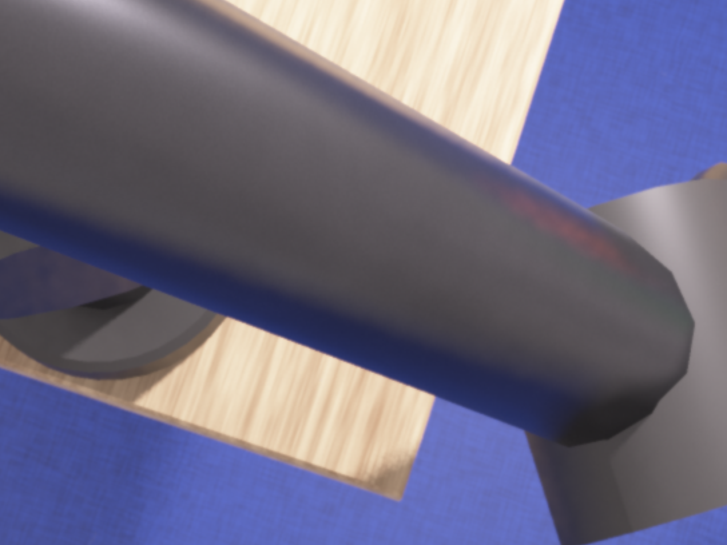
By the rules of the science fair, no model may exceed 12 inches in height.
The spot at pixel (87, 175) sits 12.5 inches from the camera.
